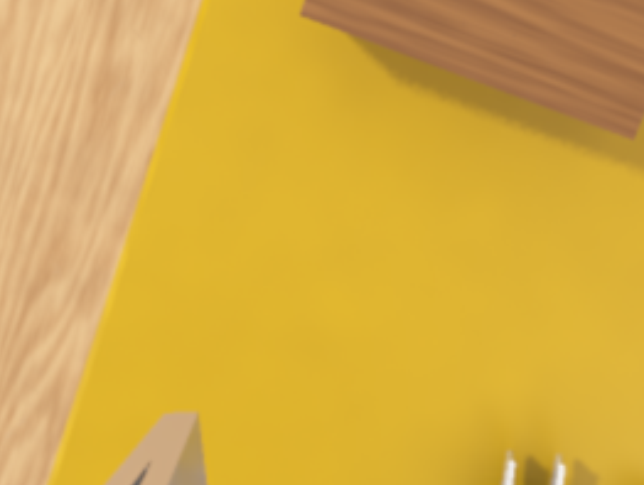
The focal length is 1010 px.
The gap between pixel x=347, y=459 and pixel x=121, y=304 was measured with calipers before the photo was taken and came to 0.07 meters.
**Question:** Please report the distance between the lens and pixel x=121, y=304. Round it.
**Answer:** 0.26 meters

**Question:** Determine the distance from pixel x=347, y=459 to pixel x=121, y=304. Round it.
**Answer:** 0.07 meters

